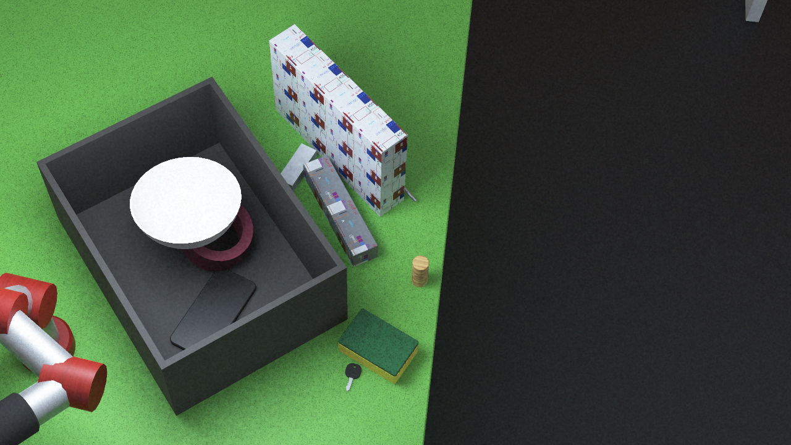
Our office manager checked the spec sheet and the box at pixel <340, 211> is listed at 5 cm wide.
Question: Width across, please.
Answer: 5 cm

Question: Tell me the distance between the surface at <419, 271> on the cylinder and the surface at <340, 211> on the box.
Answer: 17 cm

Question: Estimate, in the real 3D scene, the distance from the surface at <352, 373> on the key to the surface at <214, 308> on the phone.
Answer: 24 cm

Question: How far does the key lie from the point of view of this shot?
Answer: 207 cm

